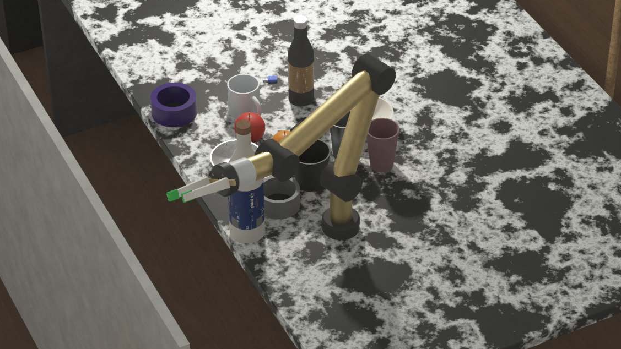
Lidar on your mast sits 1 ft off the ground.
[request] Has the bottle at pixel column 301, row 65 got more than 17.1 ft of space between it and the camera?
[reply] no
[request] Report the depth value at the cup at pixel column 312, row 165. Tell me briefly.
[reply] Estimated at 13.3 ft.
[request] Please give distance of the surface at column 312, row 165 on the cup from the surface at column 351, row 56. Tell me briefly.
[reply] 1.7 ft or so.
